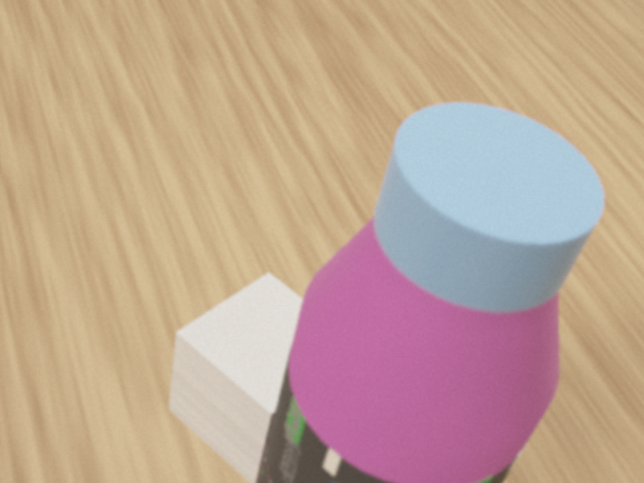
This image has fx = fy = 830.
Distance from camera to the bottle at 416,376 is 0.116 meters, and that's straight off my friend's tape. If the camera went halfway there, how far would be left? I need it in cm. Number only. 5.8
